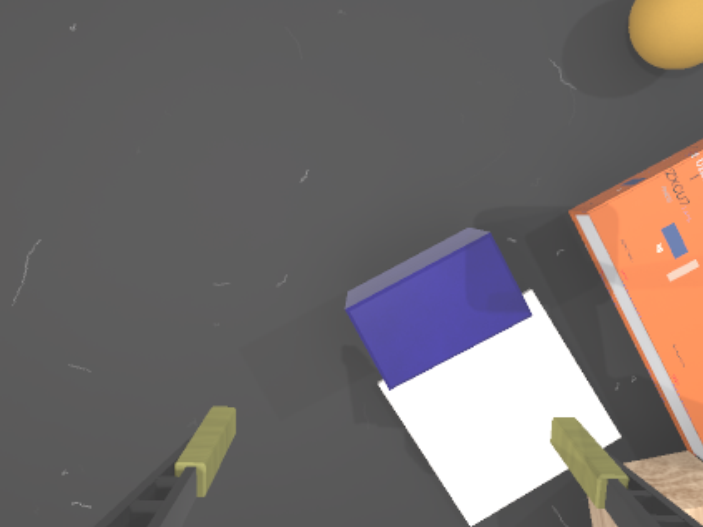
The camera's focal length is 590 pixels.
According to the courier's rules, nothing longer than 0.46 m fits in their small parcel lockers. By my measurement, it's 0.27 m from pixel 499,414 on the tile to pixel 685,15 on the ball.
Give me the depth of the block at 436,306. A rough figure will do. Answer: 0.33 m
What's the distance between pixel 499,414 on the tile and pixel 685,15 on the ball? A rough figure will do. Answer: 0.27 m
